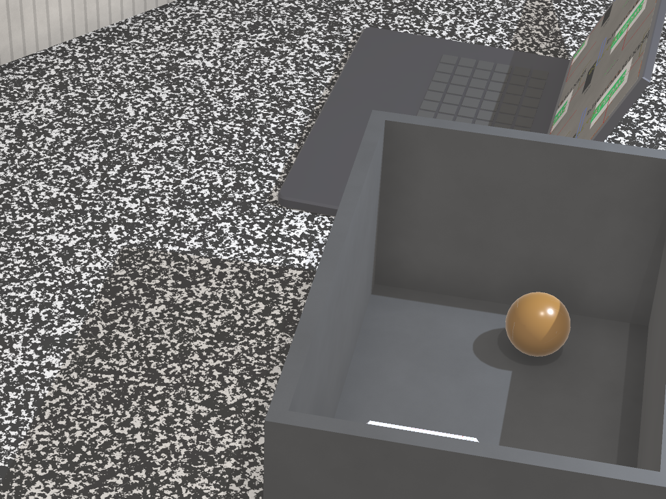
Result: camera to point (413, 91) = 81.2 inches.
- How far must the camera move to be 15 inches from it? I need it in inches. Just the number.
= 66.2
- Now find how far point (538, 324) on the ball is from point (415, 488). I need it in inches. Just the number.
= 15
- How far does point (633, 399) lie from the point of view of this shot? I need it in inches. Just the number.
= 64.6
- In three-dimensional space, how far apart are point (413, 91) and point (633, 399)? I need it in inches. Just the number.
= 22.6
